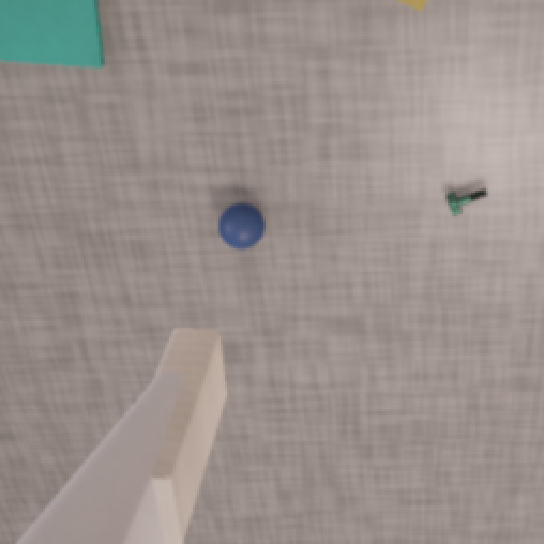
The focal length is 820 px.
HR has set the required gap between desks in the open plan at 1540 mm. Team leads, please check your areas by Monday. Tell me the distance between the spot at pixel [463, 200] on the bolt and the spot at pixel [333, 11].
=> Close to 136 mm.
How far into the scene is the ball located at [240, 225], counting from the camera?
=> Approximately 495 mm.
